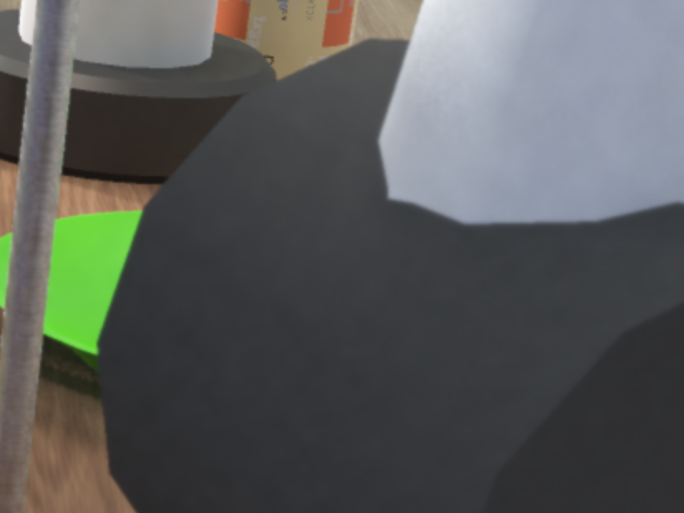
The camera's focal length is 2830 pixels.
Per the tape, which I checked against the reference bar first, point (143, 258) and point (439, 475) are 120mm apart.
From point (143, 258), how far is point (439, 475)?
120mm
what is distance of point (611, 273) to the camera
462mm
